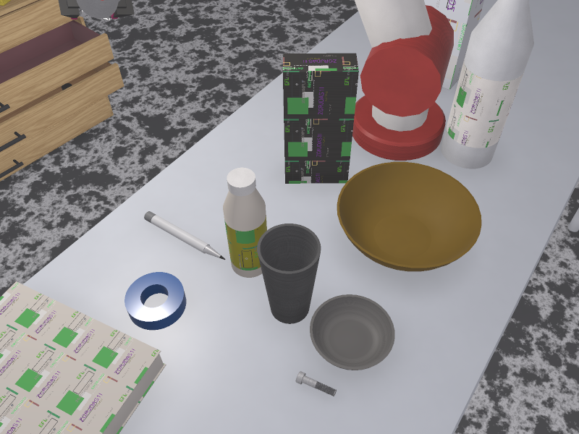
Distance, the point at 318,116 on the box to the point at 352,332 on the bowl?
Taking depth into account, the point at 318,116 on the box and the point at 352,332 on the bowl are 0.269 m apart.
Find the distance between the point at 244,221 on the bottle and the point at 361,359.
A string stretched from the point at 244,221 on the bottle to the point at 361,359 would measure 0.195 m.
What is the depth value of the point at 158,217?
The camera sees the point at 158,217 at a depth of 0.713 m.
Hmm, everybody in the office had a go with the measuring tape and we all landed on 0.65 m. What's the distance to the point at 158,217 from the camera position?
The z-distance from the camera to the point at 158,217 is 0.65 m.
